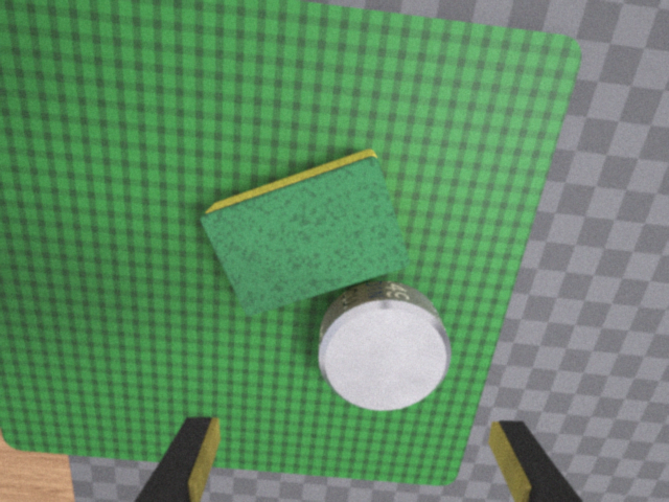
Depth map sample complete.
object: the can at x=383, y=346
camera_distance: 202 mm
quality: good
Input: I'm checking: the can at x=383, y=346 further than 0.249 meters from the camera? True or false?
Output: False
